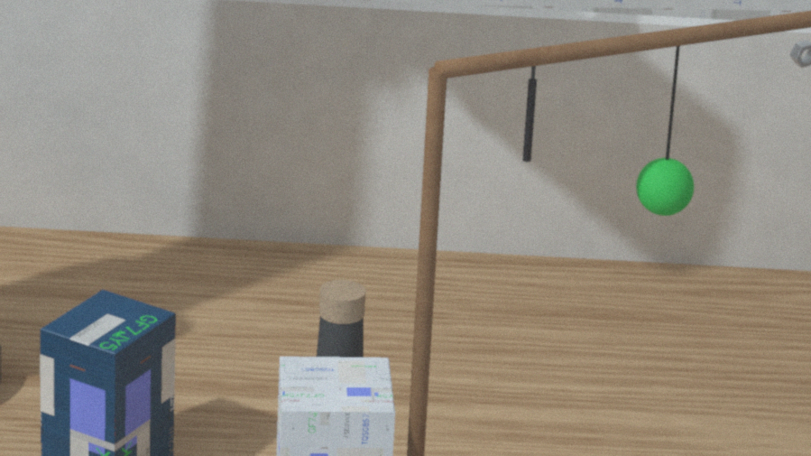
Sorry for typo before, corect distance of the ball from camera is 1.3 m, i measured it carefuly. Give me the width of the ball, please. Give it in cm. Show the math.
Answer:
Depth = 130.0 cm (as stated)
Endpoints: (636, 186), (694, 186)
Apparent size = 694 - 636 = 58 px
Focal length ≈ 2610 px
Physical size = depth × apparent size / focal length = 130.0 × 58 / 2610 = 2.9 cm
